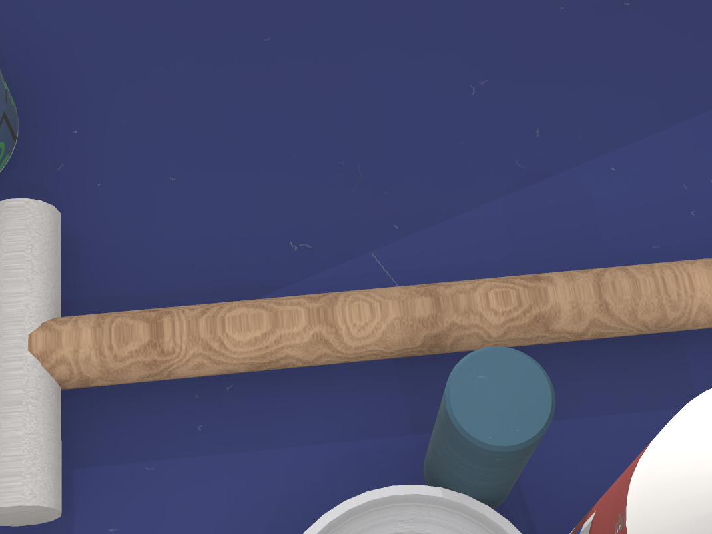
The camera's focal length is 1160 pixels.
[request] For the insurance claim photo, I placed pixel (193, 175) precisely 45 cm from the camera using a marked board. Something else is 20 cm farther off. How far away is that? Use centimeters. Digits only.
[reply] 65
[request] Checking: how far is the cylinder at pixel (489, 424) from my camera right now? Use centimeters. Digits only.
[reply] 32.6
